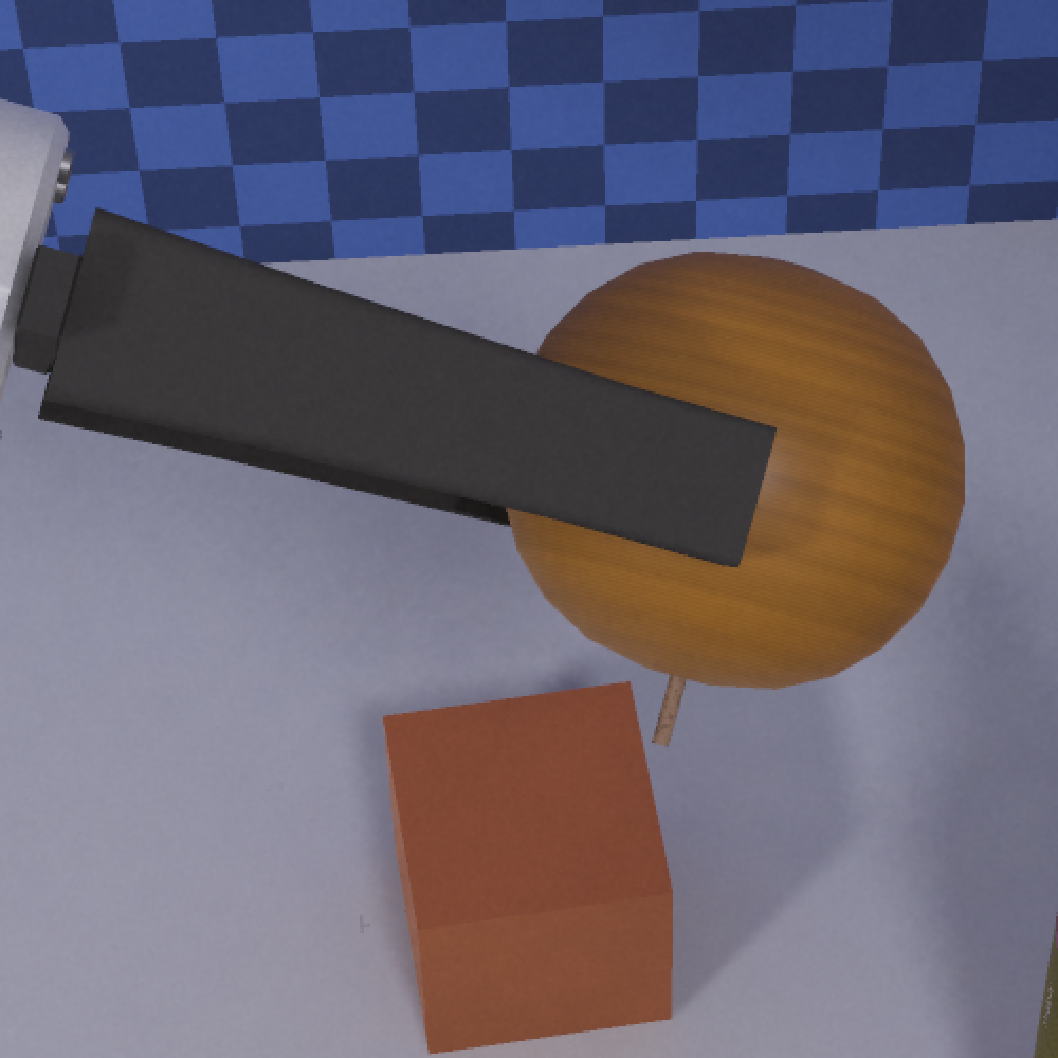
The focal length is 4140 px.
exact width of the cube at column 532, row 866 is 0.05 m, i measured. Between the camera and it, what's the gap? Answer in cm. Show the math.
Actual size = 5.0 cm (given)
Opposite edges: (403, 885), (663, 847)
Size in the image = √((663 − 403)² + (885 − 847)²) = 263 px
Depth = focal length × actual size ÷ size in the image = 4140 × 5.0 ÷ 263 = 78.7 cm
